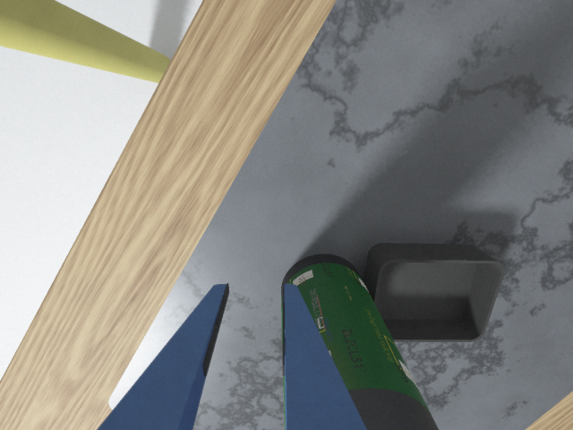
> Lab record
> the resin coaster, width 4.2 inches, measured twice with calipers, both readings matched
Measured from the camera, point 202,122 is 7.8 inches away.
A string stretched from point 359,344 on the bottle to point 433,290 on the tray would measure 5.3 inches.
